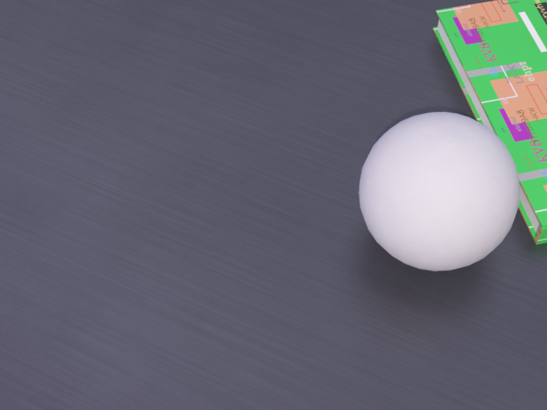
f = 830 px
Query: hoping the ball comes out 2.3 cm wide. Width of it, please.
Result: Around 6.4 cm across.
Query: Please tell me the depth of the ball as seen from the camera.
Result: 31.6 cm from the camera.
